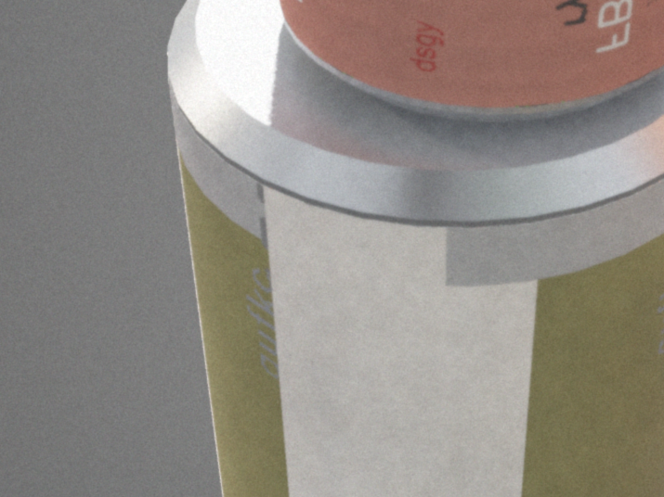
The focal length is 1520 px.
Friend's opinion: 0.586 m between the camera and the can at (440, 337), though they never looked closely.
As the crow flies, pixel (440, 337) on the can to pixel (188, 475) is 0.112 m.
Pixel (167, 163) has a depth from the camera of 0.353 m.
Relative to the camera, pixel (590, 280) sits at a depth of 0.179 m.
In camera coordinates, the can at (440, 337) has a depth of 0.181 m.
